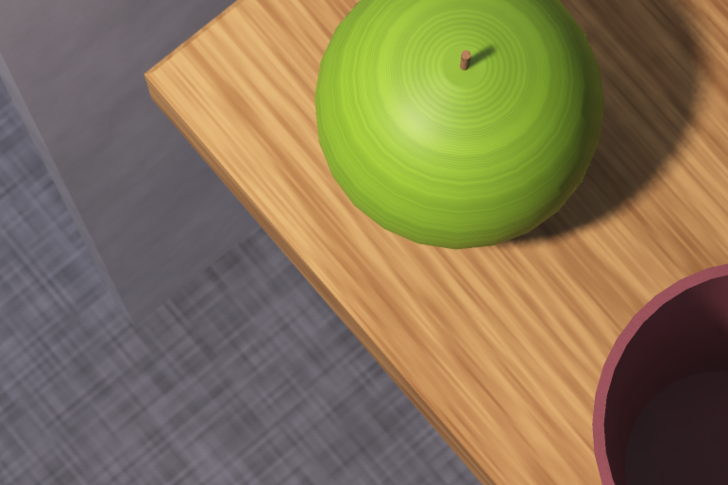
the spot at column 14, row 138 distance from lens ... 155.6 cm
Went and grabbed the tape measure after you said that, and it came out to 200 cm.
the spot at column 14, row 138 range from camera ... 200 cm
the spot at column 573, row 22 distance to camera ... 84.7 cm
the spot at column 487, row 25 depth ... 82.1 cm
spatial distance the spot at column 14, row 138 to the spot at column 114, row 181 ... 44.8 cm
